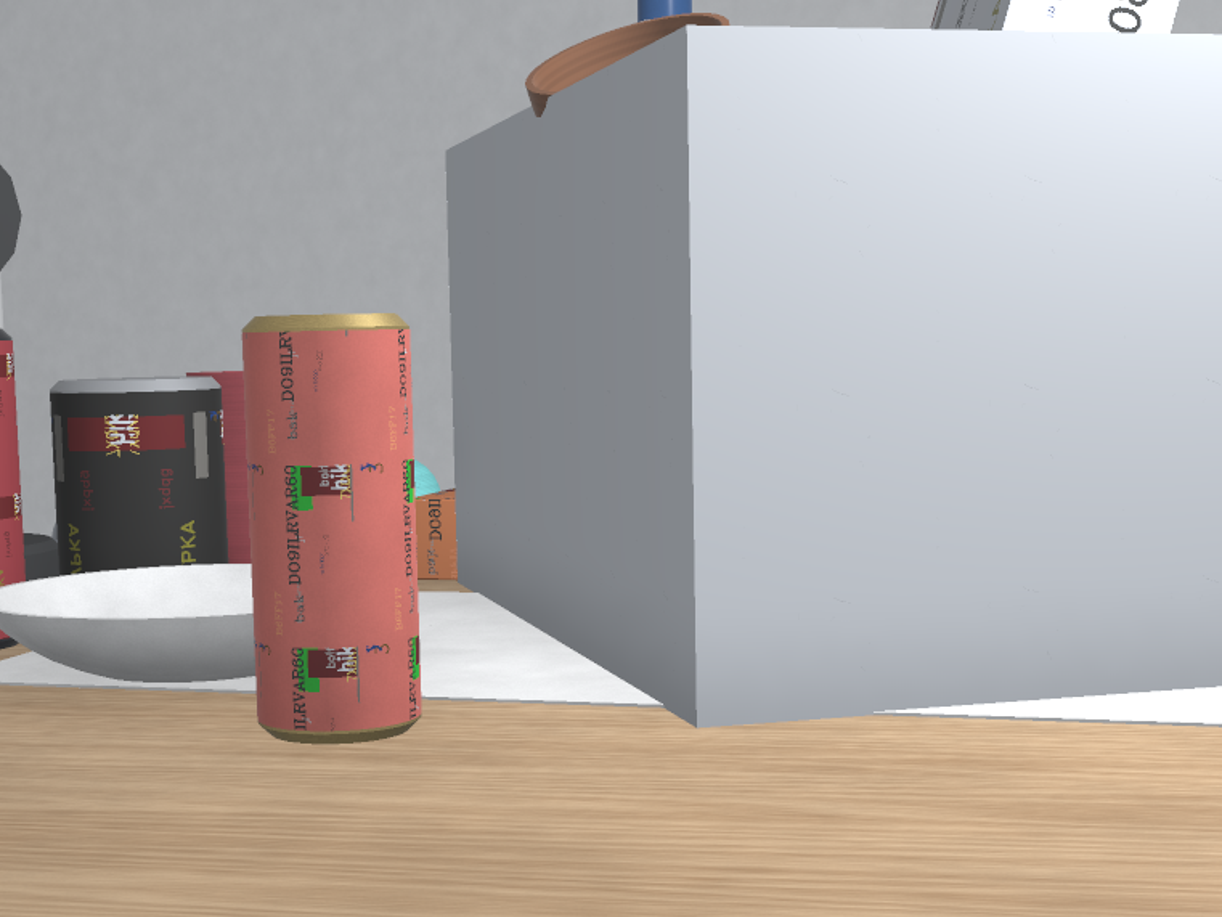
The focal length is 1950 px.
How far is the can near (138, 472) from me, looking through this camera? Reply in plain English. The z-distance from the camera to the can near (138, 472) is 83.1 cm.
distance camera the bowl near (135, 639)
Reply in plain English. The camera sees the bowl near (135, 639) at a depth of 68.6 cm.
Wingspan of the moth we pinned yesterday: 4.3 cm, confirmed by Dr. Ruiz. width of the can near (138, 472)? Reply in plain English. The width of the can near (138, 472) is 7.2 cm.
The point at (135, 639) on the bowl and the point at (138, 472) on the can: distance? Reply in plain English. Taking depth into account, the point at (135, 639) on the bowl and the point at (138, 472) on the can are 16.2 cm apart.
